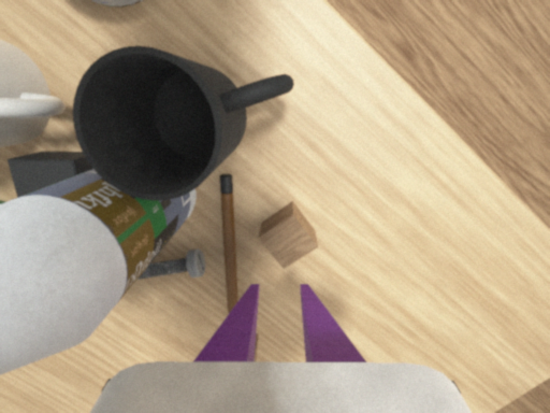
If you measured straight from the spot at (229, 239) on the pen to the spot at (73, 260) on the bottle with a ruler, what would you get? about 14.3 cm
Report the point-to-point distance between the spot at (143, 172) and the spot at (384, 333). about 24.6 cm
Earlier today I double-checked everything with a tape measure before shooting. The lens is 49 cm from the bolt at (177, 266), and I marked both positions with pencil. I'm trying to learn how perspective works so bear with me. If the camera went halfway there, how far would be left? 24.5 cm
